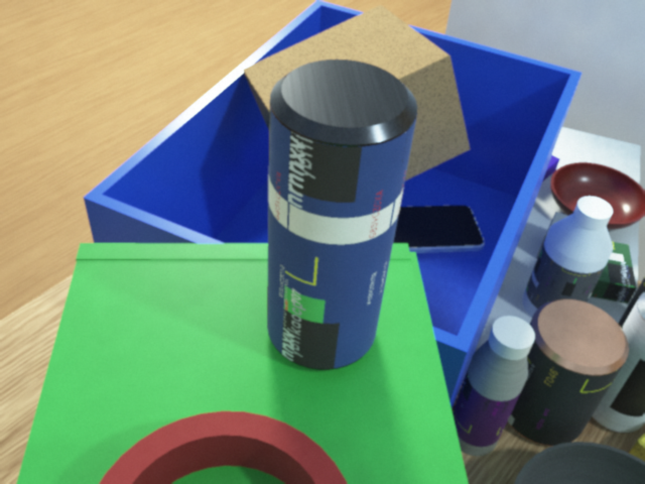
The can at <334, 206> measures 0.05 m across.
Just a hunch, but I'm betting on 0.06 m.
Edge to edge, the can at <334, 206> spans 0.05 m.
